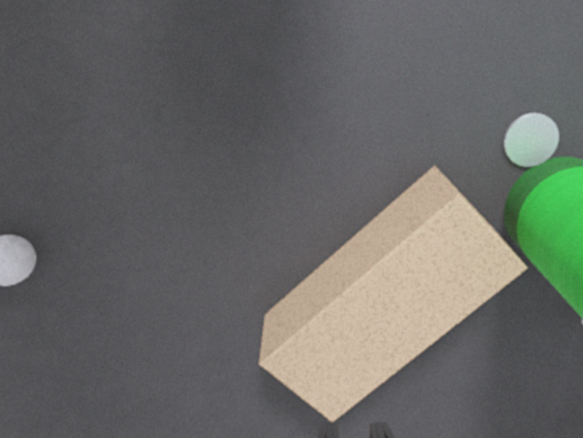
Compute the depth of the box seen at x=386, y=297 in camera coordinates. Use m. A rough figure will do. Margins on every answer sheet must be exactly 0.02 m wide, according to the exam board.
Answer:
I'd estimate 0.19 m.
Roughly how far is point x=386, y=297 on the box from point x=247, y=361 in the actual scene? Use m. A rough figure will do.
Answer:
It comes to 0.09 m.
